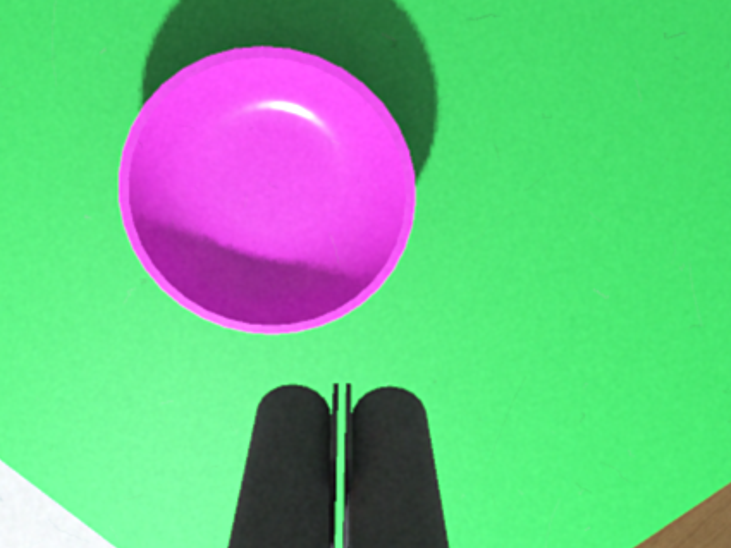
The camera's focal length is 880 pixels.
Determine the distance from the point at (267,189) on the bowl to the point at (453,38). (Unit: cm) About 7 cm apart.
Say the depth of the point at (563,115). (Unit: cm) 28 cm.
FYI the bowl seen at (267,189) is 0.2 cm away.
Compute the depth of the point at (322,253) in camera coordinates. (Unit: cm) Its depth is about 29 cm.
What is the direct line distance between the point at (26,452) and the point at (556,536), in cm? Around 21 cm, point to point.
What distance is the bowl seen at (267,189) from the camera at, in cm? I think there's been a mix-up: it looks like 28 cm, not 0.2 cm.
